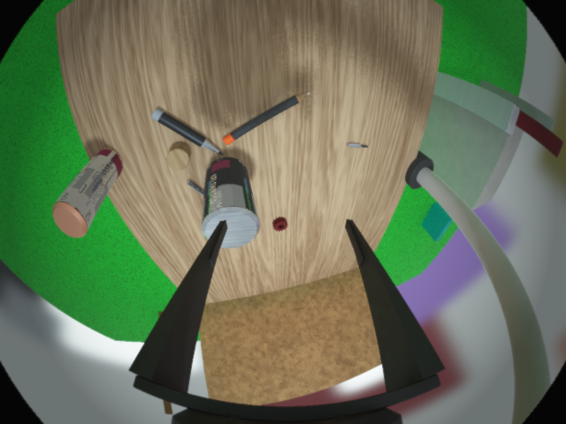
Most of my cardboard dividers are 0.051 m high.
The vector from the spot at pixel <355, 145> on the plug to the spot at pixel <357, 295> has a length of 0.557 m.
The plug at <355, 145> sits 0.312 m from the camera.
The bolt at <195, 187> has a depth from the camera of 0.288 m.
